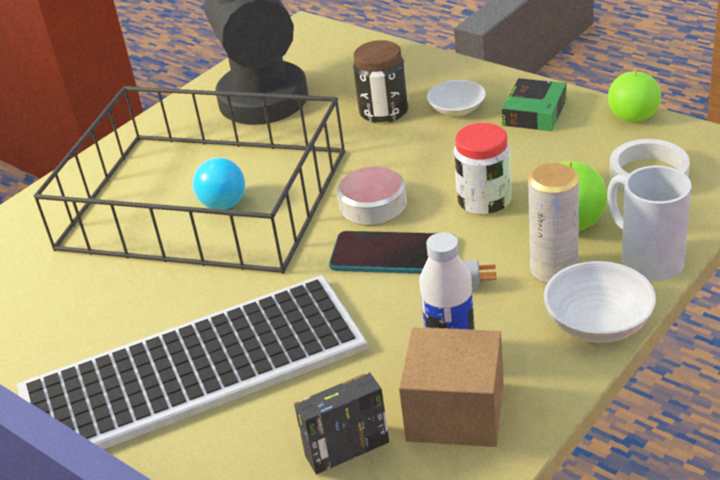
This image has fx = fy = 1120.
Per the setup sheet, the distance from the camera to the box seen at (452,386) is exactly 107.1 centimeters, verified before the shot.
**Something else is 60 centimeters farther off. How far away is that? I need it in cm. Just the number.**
167.1

